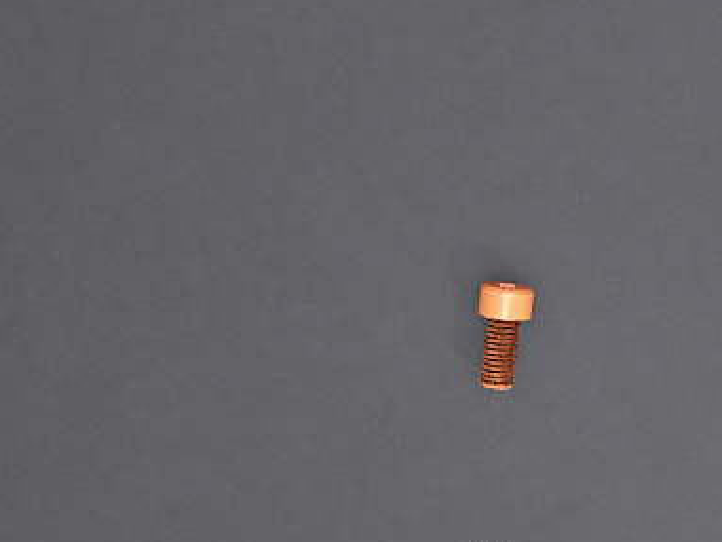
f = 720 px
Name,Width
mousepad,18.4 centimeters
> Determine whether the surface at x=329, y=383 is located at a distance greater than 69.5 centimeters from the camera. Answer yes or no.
no
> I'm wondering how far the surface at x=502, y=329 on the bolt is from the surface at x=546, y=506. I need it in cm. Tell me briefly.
My estimate is 12.2 centimeters.
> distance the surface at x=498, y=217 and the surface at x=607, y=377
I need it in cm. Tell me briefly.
About 11.8 centimeters, straight-line.
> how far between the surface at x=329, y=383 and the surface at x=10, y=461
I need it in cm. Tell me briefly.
Roughly 19.9 centimeters.
